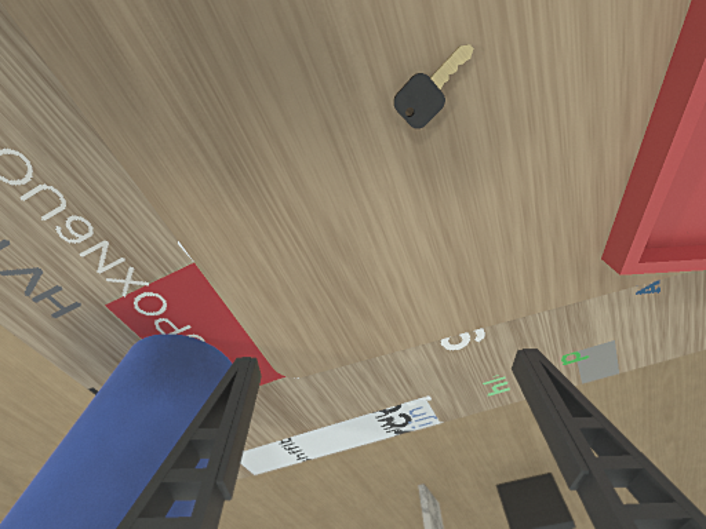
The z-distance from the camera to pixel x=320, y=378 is 255 millimeters.
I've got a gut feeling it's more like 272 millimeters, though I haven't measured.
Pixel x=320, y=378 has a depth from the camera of 255 millimeters.
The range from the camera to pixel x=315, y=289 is 212 millimeters.
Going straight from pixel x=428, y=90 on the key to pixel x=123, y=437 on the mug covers 218 millimeters.
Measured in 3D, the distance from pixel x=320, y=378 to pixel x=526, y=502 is 1871 millimeters.
